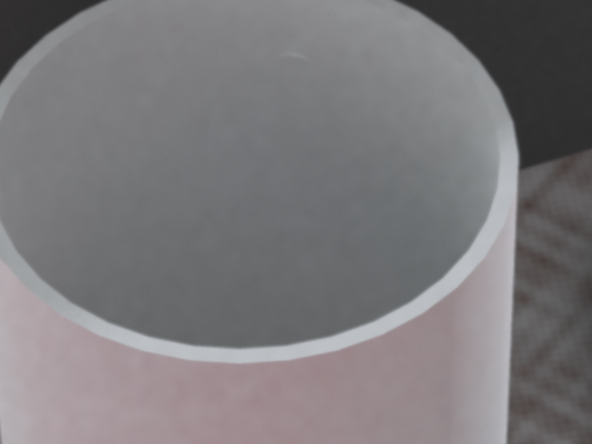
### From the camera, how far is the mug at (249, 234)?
approximately 699 millimetres

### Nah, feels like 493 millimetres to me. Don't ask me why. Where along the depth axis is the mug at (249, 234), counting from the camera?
approximately 699 millimetres

